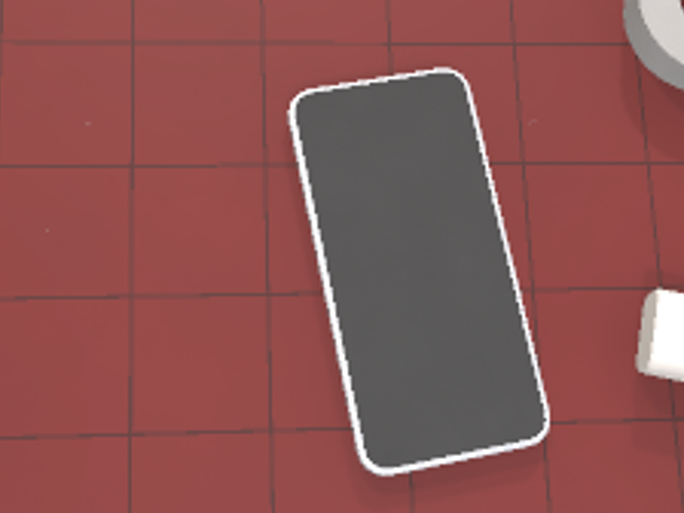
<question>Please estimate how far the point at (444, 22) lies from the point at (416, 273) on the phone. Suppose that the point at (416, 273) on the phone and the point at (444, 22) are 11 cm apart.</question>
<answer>11 cm</answer>
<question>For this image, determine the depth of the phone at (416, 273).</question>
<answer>About 47.2 cm</answer>
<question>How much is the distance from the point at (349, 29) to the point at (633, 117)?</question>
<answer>About 12.3 cm</answer>
